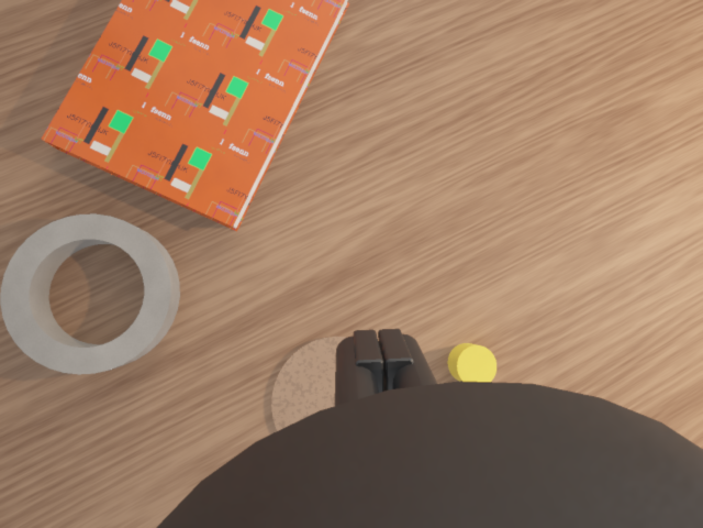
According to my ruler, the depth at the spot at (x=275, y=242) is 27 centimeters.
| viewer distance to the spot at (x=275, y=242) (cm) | 27 |
